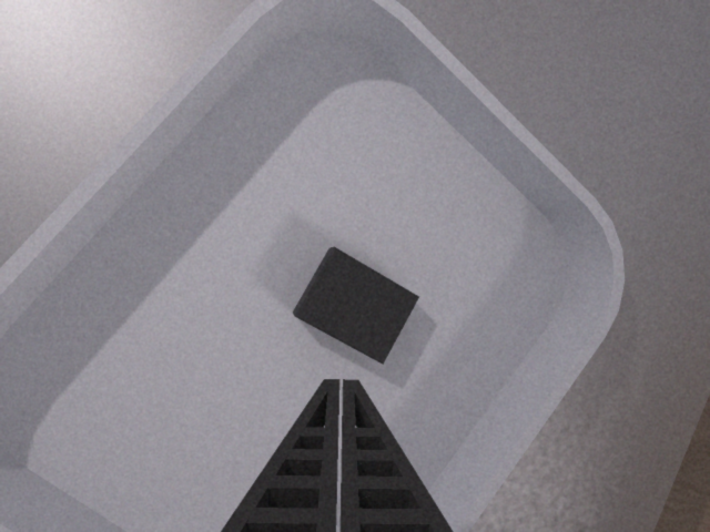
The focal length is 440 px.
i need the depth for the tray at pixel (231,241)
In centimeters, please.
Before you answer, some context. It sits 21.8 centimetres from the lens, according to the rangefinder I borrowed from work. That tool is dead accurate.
21.8
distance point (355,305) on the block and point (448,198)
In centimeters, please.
8.2
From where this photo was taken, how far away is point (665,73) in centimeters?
27.4
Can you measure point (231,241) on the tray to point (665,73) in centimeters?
28.3
